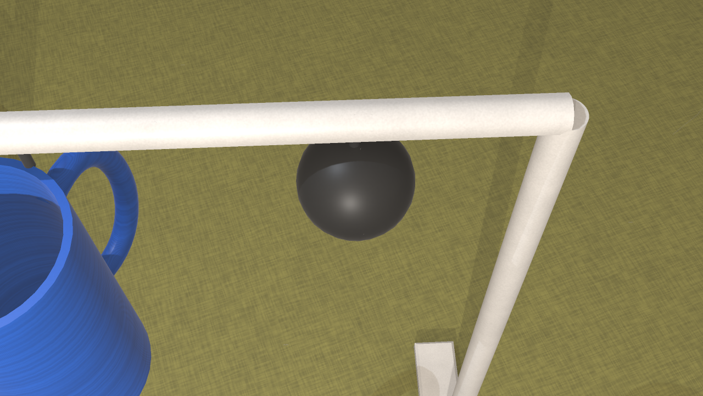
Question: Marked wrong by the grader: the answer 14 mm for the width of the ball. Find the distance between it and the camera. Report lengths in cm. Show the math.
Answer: True span ≈ 4.1 cm
Opposite edges: (297, 193), (414, 189)
Span in the image = √((414 − 297)² + (193 − 189)²) = 117 px
Focal length ≈ 810 px
Depth = focal length × true span ÷ span in the image = 810 × 4.1 ÷ 117 = 28.4 cm
